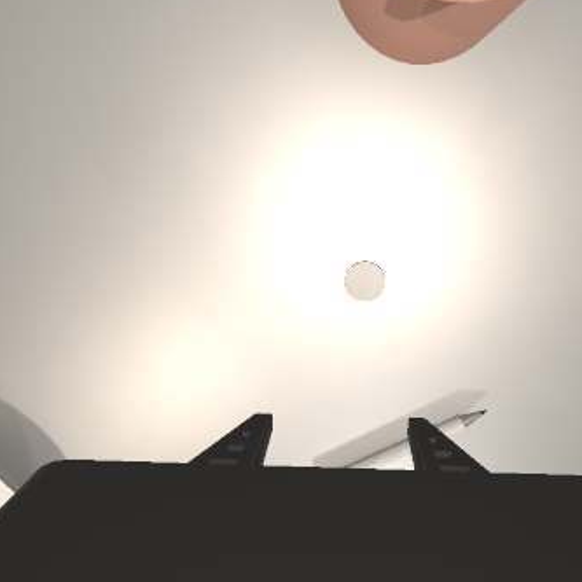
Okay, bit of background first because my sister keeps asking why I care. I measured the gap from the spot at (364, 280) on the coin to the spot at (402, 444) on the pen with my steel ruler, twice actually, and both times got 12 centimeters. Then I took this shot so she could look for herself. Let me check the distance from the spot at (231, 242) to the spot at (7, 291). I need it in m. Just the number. 0.15
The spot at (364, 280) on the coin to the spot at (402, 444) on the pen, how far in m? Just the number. 0.12
